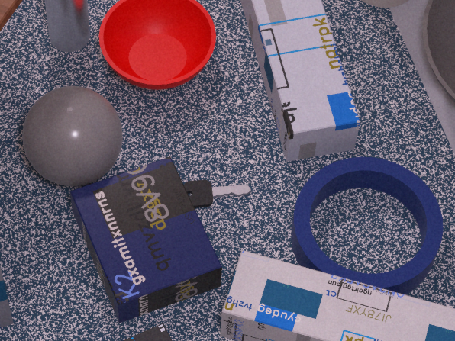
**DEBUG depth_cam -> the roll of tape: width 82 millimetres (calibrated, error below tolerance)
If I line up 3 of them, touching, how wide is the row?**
246 millimetres

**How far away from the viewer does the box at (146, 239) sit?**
783 millimetres

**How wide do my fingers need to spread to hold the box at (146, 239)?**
62 millimetres

